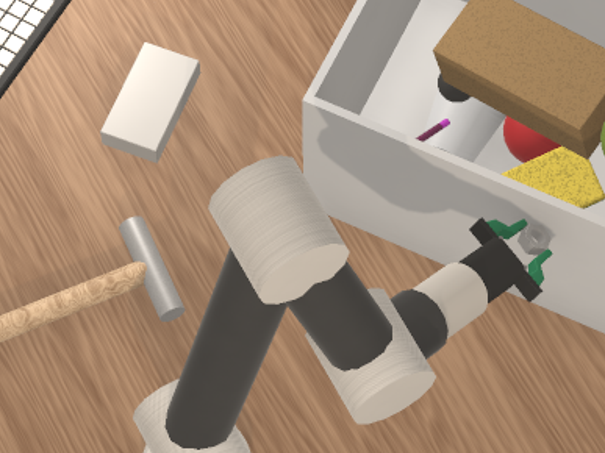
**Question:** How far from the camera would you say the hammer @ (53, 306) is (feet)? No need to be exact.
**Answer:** approx. 7 ft

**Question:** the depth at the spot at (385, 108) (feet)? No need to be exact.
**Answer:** approx. 8 ft

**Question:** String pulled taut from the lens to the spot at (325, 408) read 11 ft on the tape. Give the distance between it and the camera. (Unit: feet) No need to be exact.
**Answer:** 11 ft

